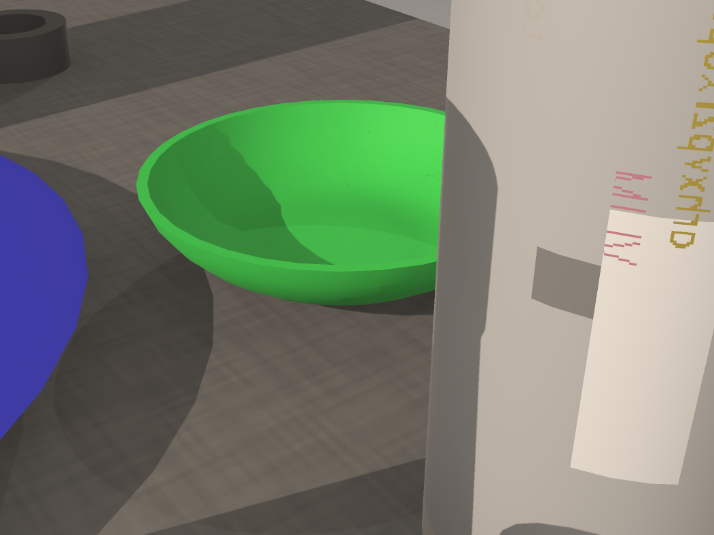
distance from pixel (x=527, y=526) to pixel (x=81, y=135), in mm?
roughly 266 mm

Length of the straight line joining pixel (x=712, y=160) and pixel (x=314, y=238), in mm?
roughly 181 mm

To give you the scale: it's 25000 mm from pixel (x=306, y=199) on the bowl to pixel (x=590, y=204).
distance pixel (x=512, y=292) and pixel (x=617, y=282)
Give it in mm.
roughly 15 mm

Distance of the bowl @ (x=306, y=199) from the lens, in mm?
roughly 303 mm

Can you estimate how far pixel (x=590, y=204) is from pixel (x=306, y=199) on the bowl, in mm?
25000 mm can't be right. It looks like about 194 mm.

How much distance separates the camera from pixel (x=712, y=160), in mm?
roughly 107 mm

